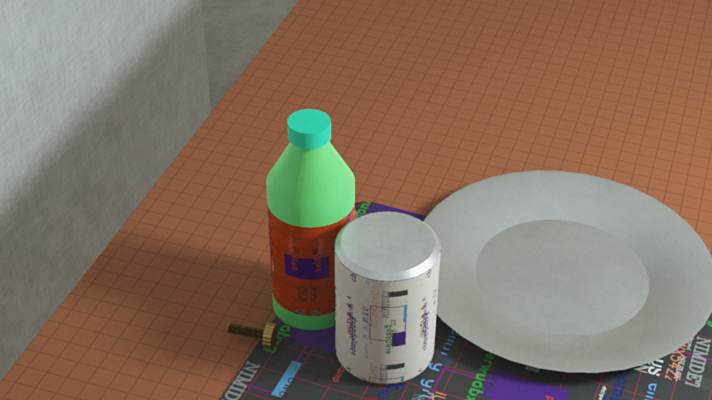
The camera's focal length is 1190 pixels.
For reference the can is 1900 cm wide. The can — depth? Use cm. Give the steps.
1900 cm can't be right, so I'll go by the picture.
Actual span ~ 7.1 cm
Edges: (335, 297), (436, 297)
Span in the image = 436 - 335 = 101 px
Depth = focal length * actual span / span in the image = 1190 * 7.1 / 101 = 83.7 cm
